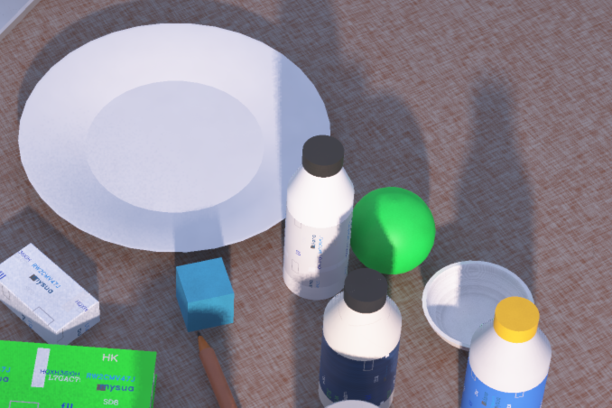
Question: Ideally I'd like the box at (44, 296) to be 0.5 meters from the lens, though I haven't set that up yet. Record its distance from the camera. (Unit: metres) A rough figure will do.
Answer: ~1.6 meters

